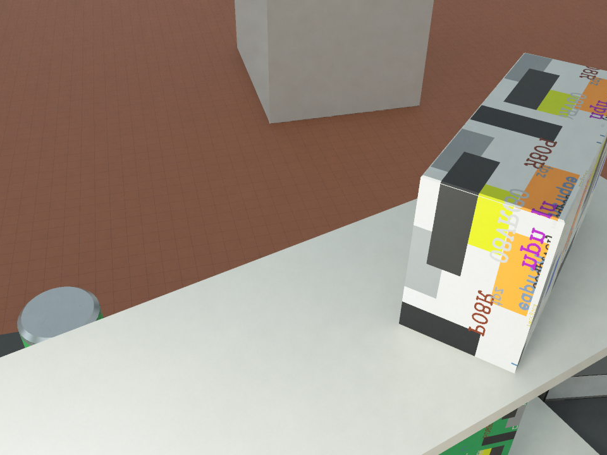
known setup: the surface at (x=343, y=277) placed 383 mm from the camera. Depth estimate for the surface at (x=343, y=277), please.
383 mm
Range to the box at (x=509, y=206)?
Approx. 278 mm
